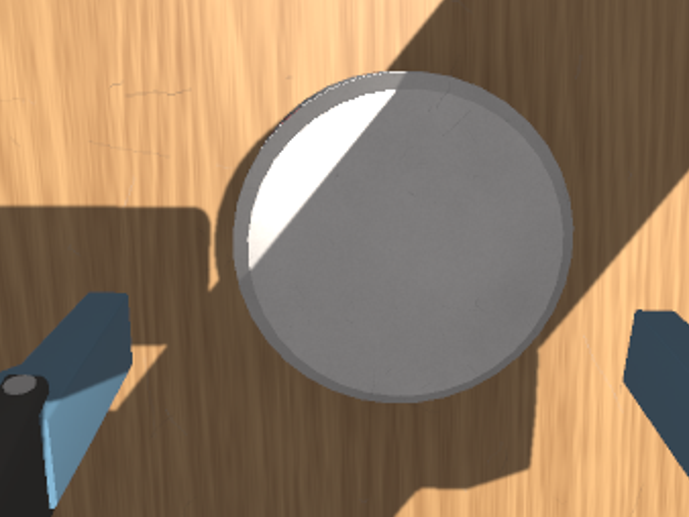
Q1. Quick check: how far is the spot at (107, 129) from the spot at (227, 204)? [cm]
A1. roughly 4 cm

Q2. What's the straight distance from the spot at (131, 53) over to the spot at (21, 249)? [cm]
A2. roughly 6.5 cm

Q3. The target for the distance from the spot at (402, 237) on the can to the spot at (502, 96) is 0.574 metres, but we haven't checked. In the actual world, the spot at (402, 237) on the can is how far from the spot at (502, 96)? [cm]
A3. roughly 5.8 cm

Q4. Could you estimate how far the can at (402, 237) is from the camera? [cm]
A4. roughly 17.1 cm

